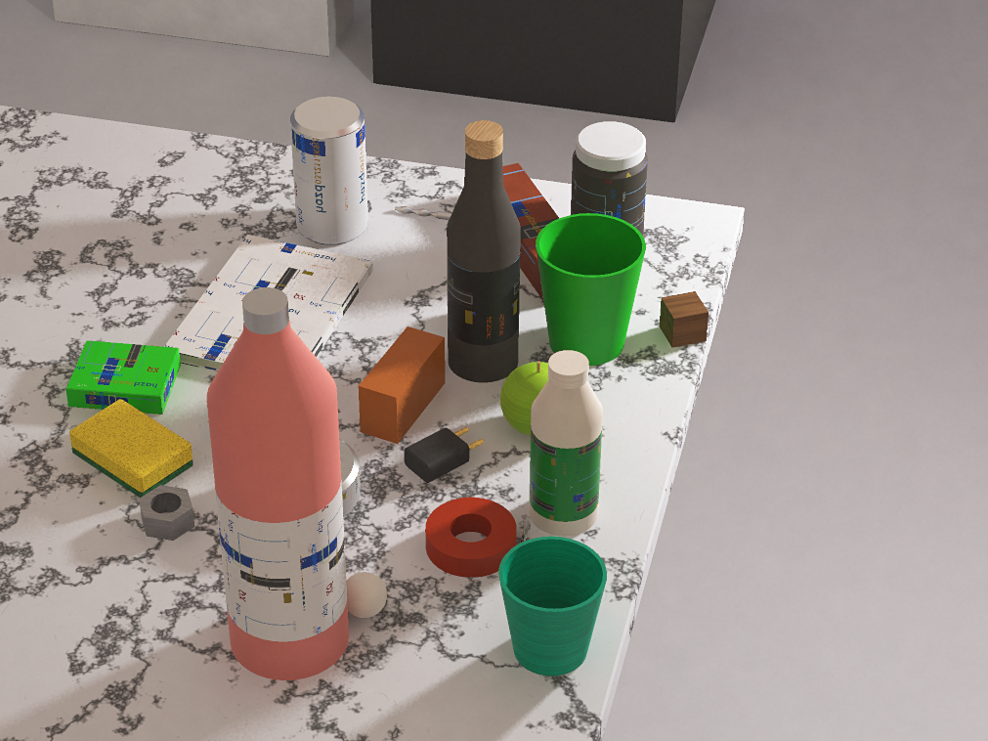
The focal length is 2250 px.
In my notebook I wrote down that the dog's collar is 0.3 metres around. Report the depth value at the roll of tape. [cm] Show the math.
Actual size ≈ 6.9 cm
Edge pixels: (425, 537), (515, 537)
Apparent size = 515 - 425 = 90 px
Distance from the camera = focal length · actual size / apparent size = 2250 · 6.9 / 90 = 172.5 cm
